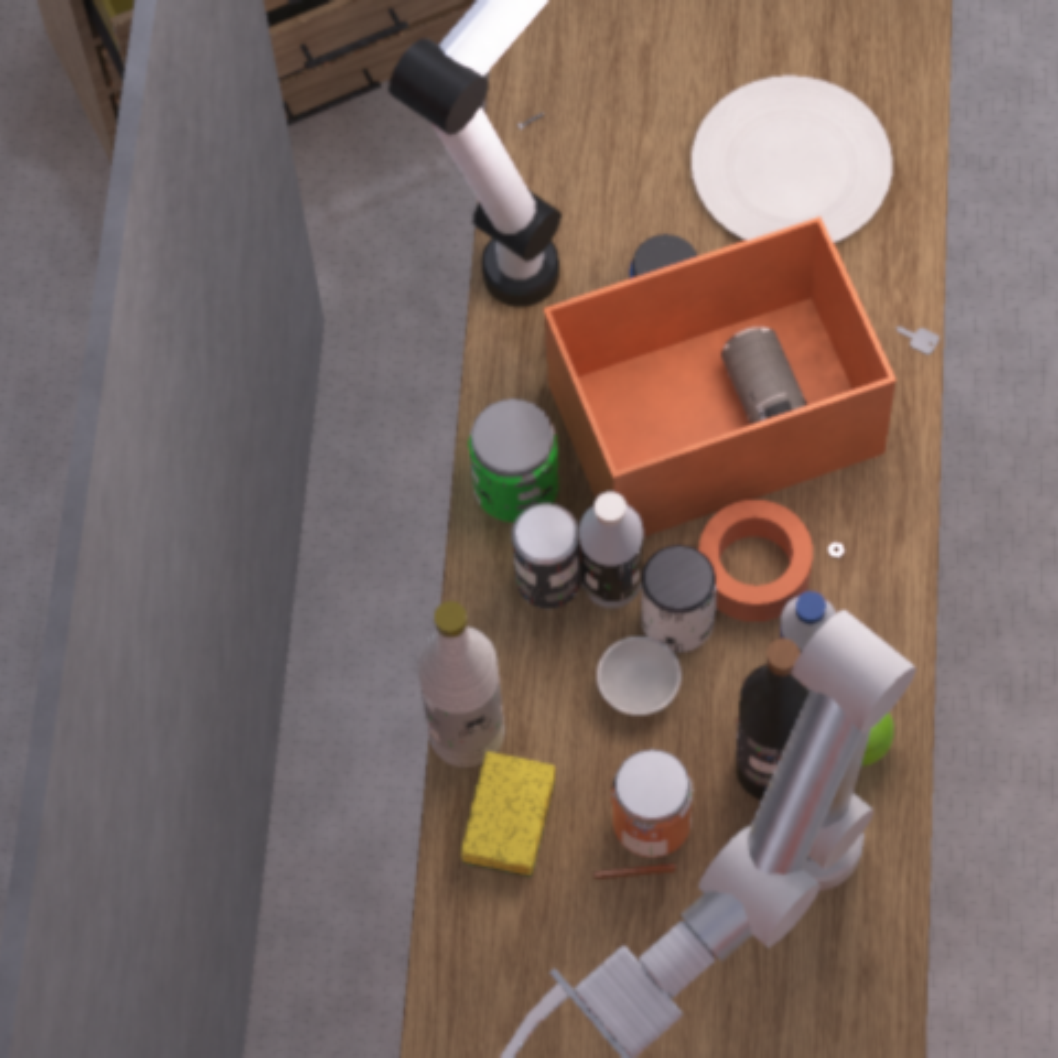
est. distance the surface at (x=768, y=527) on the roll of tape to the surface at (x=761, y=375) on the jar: 0.16 m
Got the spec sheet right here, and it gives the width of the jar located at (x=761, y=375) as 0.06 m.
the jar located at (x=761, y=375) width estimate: 0.06 m
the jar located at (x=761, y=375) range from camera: 3.5 m
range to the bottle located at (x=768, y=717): 3.19 m
